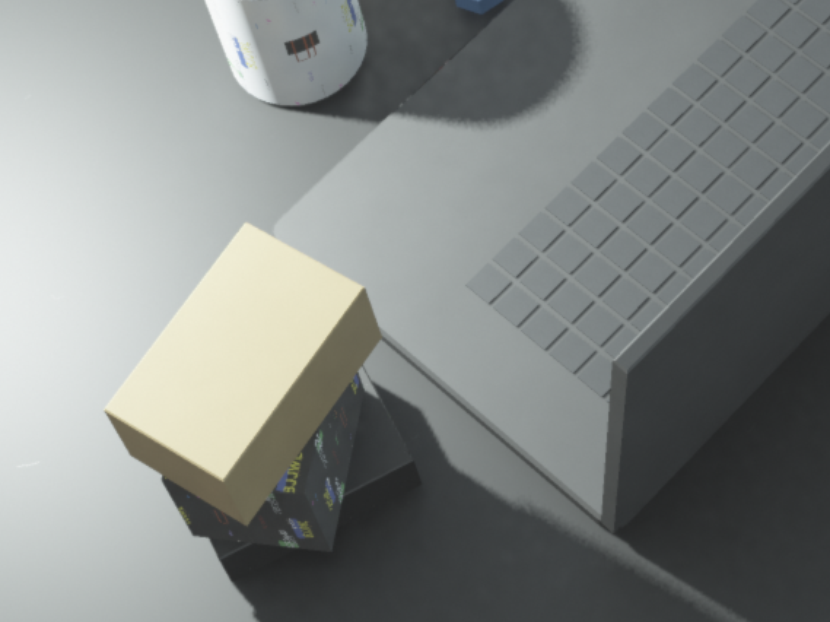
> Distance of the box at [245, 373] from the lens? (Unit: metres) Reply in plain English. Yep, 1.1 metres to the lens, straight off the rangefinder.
1.1 metres.
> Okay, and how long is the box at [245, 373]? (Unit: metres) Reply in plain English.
0.112 metres end to end.
